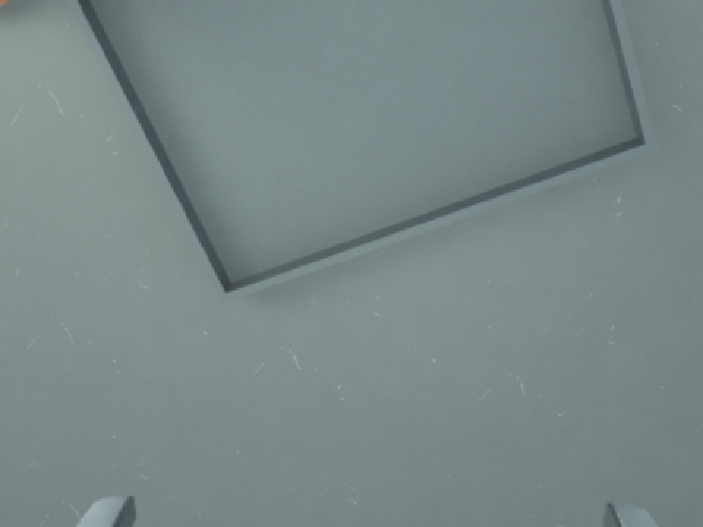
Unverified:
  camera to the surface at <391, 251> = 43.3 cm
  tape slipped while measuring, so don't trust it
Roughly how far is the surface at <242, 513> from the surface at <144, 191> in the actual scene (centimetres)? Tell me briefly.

Close to 24.8 cm.

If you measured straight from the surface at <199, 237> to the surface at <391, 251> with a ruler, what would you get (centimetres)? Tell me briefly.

Around 11.6 cm, point to point.

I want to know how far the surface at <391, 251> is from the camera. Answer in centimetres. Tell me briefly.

Somewhere near 44.1 cm.

